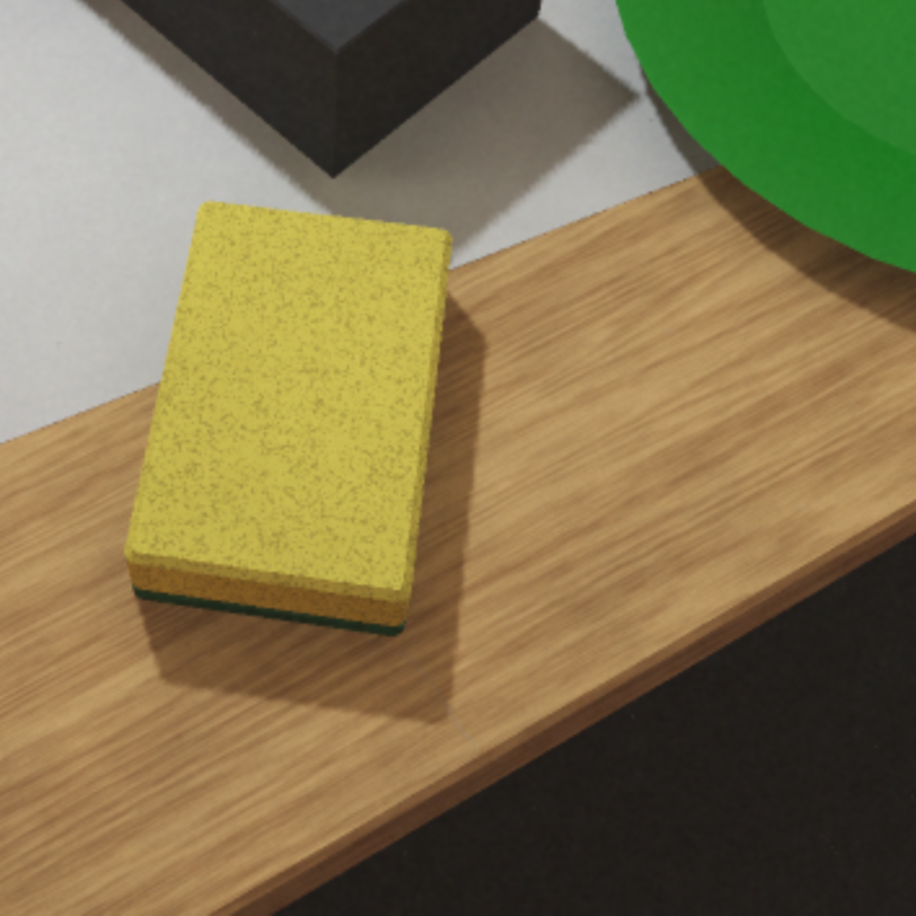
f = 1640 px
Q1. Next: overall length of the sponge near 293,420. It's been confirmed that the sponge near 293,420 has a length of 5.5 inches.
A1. 5.5 inches

